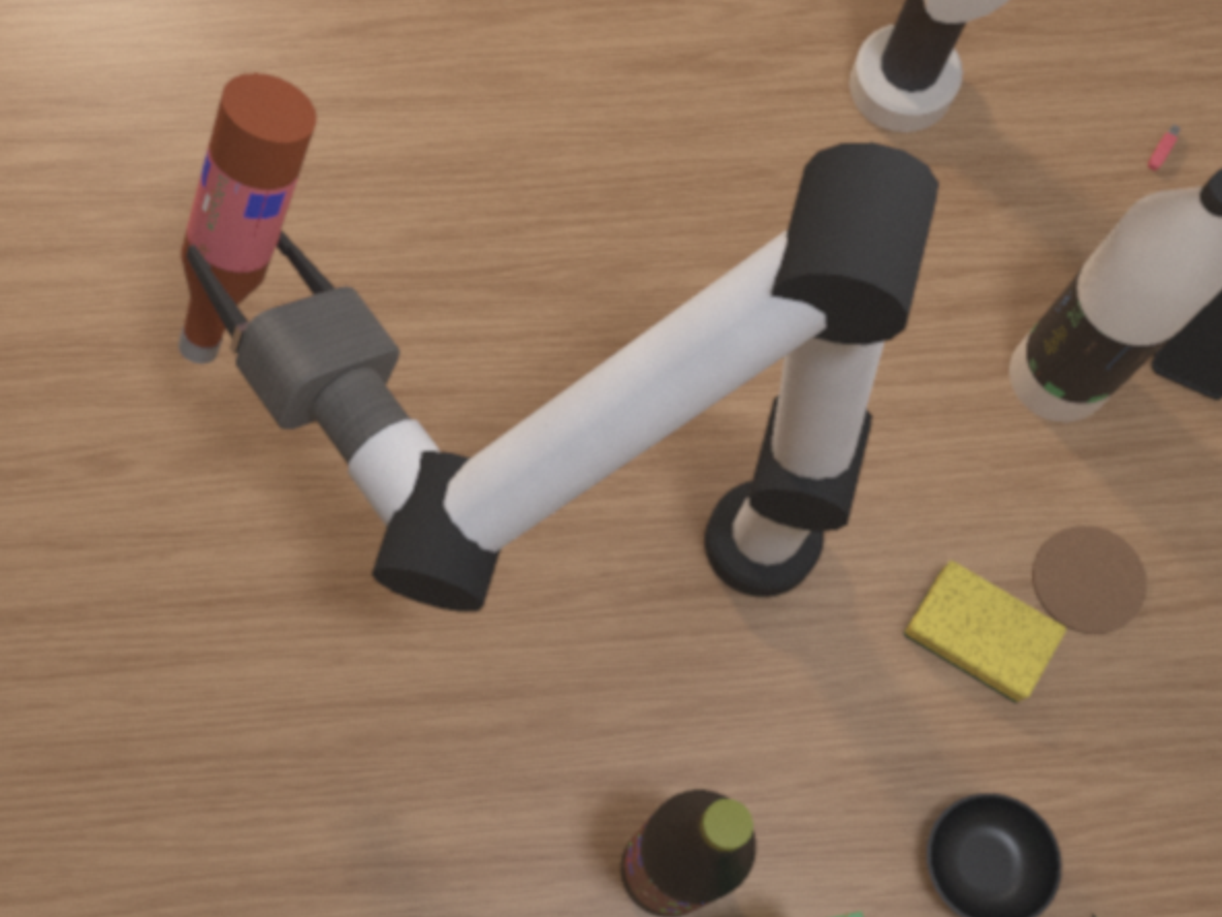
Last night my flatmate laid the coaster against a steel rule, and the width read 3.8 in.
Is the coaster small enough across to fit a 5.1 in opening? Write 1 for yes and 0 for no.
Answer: 1
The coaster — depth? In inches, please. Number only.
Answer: 50.7
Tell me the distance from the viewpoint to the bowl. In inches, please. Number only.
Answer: 48.2
